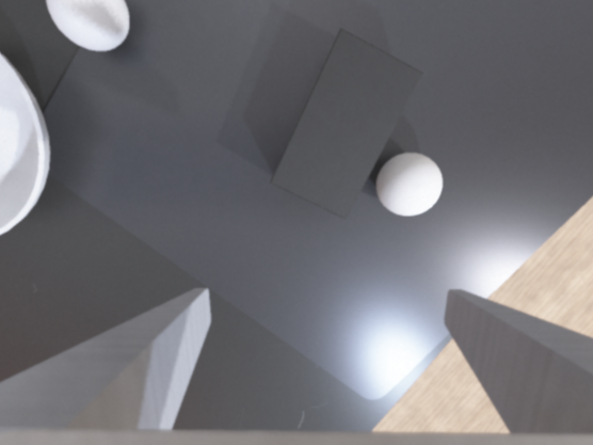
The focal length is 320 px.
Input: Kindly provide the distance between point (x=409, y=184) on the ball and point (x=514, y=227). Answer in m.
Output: 0.107
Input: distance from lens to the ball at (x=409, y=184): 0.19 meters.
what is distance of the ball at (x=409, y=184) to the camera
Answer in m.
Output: 0.19
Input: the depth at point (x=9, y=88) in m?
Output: 0.209
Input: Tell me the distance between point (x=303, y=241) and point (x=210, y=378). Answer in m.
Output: 0.147
